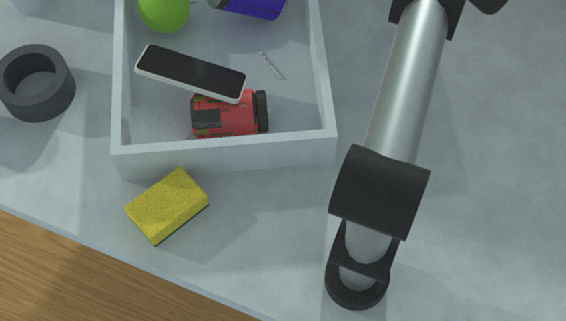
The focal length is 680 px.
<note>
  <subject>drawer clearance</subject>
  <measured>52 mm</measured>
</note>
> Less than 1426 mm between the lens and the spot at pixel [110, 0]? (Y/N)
Y
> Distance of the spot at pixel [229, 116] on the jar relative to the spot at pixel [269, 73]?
Approximately 137 mm
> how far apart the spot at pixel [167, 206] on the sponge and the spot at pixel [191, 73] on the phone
Approximately 185 mm
